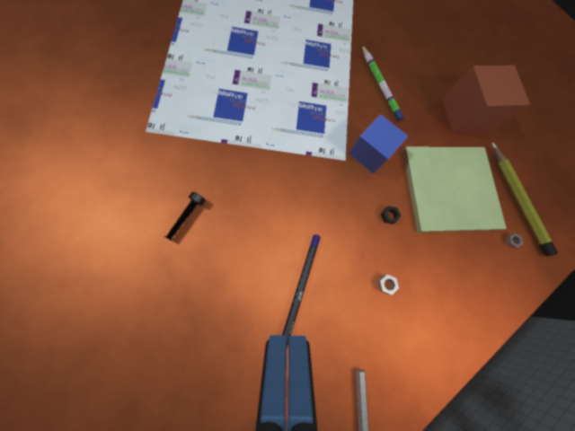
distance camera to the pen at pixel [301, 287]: 24cm.
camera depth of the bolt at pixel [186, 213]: 24cm.
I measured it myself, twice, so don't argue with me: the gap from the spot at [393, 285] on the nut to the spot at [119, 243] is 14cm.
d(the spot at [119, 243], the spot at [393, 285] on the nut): 14cm.
